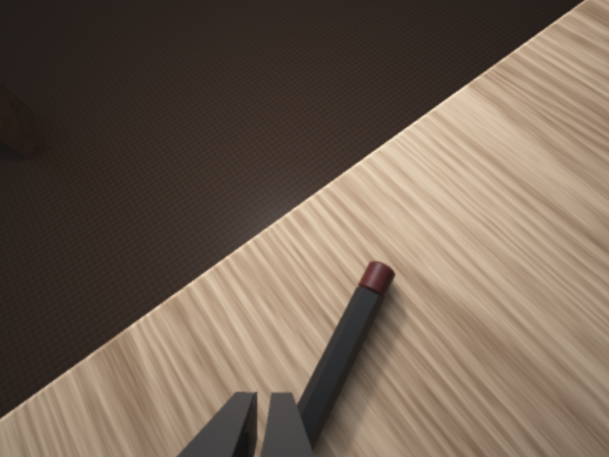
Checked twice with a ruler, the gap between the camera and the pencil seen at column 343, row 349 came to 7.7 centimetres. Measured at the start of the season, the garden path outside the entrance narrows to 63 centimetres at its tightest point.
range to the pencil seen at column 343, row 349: 7.7 centimetres
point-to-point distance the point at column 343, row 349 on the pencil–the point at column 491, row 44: 109.1 centimetres
